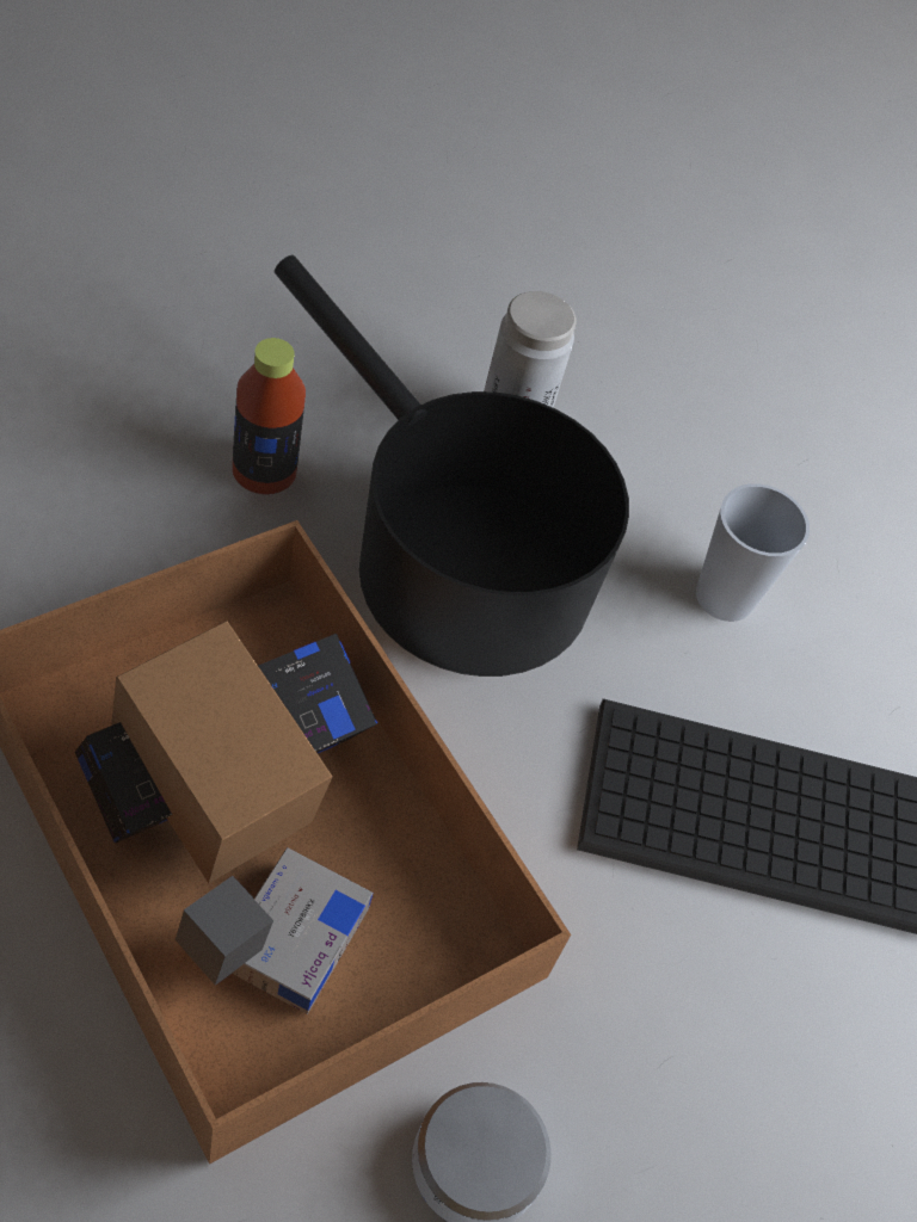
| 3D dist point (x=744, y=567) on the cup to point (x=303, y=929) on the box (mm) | 447 |
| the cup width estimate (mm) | 64 |
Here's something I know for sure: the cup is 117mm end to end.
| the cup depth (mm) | 1192 |
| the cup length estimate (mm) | 117 |
